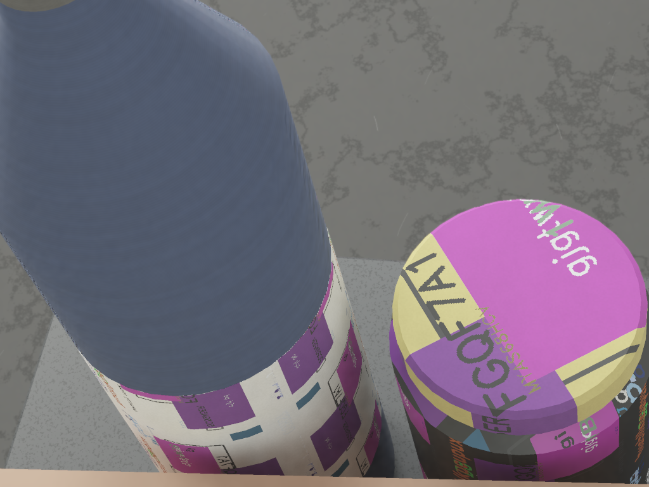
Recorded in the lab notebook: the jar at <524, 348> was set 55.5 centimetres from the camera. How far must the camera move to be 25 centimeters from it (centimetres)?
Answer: 30.5
